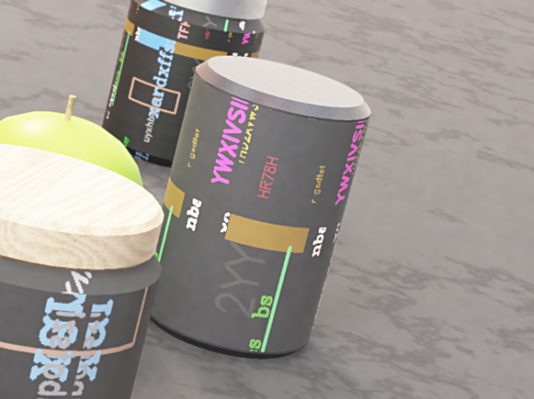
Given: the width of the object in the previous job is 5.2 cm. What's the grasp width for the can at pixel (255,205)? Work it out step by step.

Depth ≈ 78.2 cm
Endpoints: (167, 187), (338, 230)
Size in pixels = √((338 − 167)² + (230 − 187)²) = 176 px
Focal length ≈ 1910 px
Actual size = depth × size in pixels / focal length = 78.2 × 176 / 1910 = 7.2 cm
